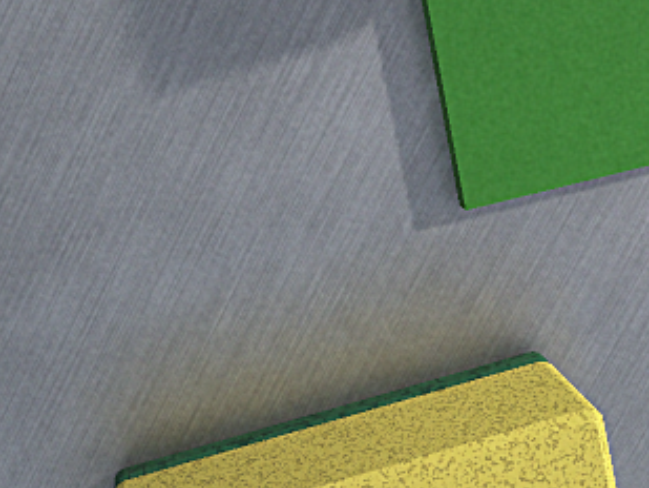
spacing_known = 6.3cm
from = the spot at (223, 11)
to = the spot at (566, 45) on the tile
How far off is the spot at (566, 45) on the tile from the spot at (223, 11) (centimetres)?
6.3 cm.
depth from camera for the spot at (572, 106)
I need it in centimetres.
26.1 cm.
